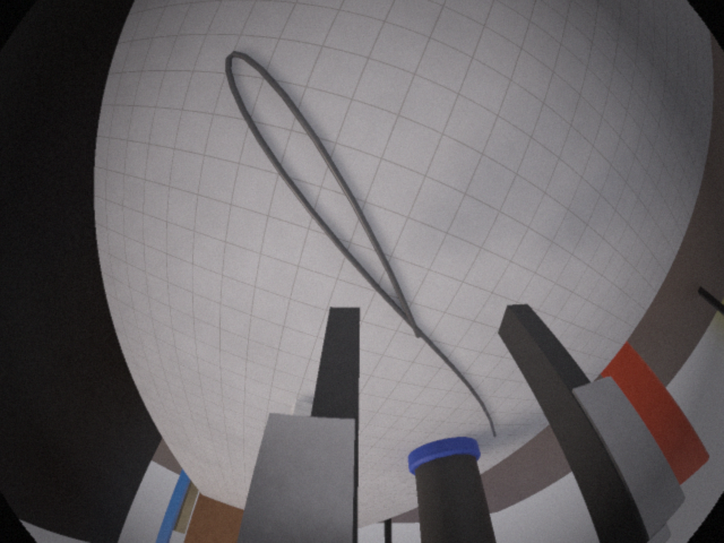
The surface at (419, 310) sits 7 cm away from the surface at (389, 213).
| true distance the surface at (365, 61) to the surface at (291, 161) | 7 cm. |
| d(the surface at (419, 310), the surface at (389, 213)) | 7 cm. |
